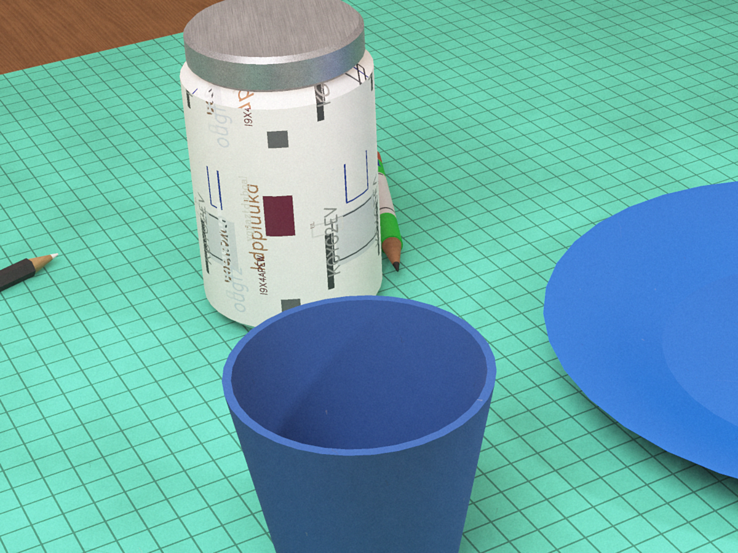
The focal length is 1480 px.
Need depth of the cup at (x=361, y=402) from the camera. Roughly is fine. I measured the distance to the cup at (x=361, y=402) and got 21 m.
Roughly 21 inches. The 21 m figure must have the wrong number or unit.

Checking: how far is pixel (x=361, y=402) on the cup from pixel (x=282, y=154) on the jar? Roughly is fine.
Around 5 inches.

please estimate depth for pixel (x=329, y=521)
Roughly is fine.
Around 18 inches.

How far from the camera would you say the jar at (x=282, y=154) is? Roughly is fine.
Around 23 inches.

